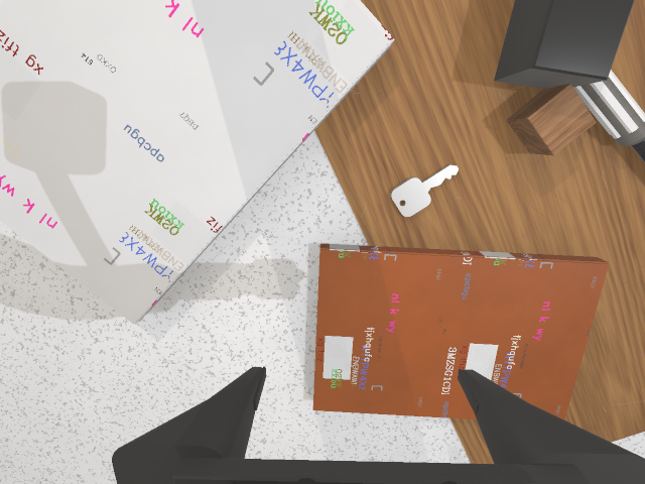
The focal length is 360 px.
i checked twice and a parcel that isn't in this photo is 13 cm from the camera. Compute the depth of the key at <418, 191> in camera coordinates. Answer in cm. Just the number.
23.4
